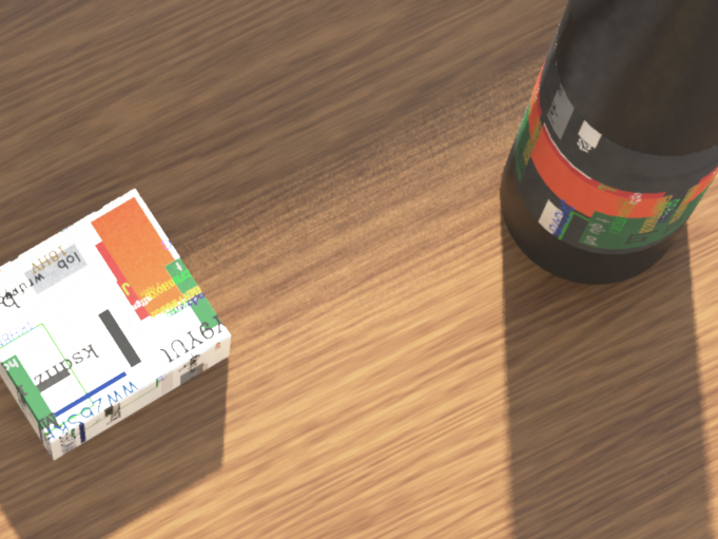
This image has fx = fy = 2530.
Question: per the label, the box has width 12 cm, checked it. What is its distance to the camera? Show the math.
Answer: True span = 12.0 cm (given)
Edge pixels: (2, 378), (185, 268)
Span in the image = sqrt((185 - 2)^2 + (378 - 268)^2) = 214 px
Distance from the camera = focal length * true span / span in the image = 2530 * 12.0 / 214 = 141.9 cm
